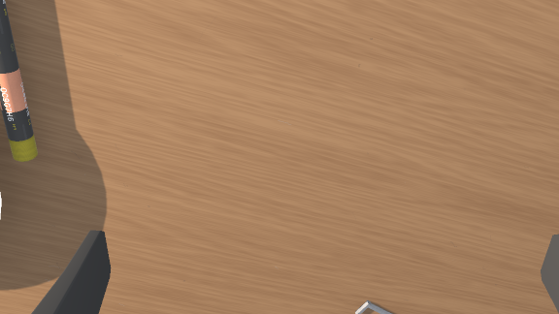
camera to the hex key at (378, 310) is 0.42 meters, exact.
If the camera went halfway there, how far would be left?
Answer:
0.21 meters
